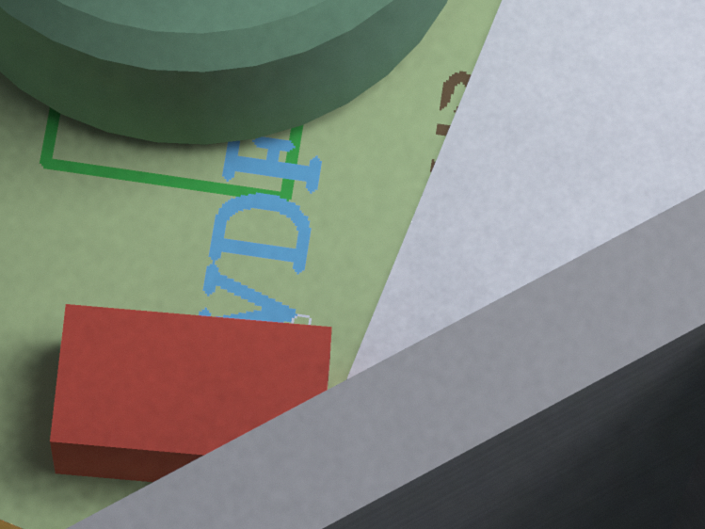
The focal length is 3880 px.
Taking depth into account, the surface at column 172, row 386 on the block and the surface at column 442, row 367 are 9 in apart.
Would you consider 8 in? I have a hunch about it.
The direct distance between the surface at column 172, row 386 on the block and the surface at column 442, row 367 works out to 9 in.
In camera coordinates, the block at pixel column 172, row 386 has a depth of 21 in.
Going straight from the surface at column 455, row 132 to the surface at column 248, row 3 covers 2 in.
